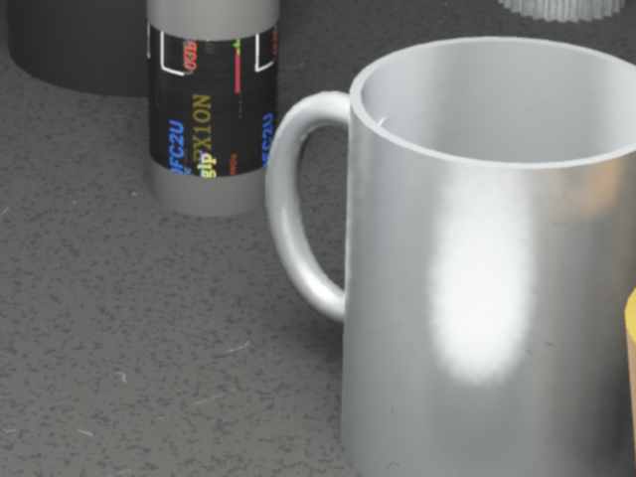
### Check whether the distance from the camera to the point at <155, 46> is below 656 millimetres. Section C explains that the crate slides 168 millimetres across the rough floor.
no

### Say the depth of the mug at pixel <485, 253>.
around 606 millimetres

